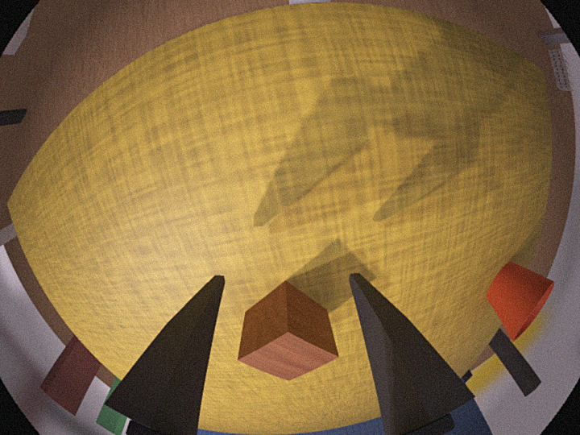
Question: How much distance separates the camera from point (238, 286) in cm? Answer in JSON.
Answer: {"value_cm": 14}

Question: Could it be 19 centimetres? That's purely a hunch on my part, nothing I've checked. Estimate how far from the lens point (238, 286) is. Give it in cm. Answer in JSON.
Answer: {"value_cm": 14}

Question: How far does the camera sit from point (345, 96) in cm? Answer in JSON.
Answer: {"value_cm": 10}

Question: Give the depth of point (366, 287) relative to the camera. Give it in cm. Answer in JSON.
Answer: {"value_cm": 9}

